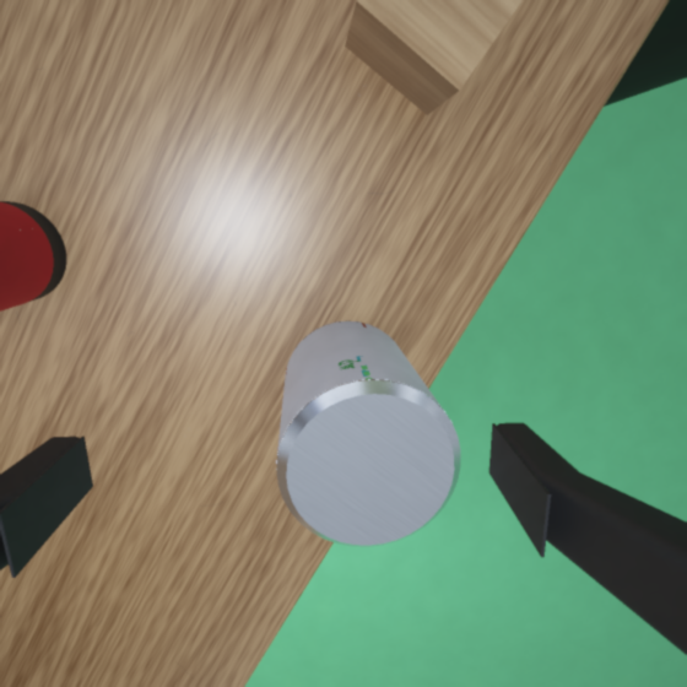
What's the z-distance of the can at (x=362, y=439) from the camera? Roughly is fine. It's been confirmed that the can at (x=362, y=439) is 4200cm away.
I think there's been a mix-up: it looks like 18cm, not 4200cm.
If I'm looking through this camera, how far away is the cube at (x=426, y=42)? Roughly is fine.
20cm
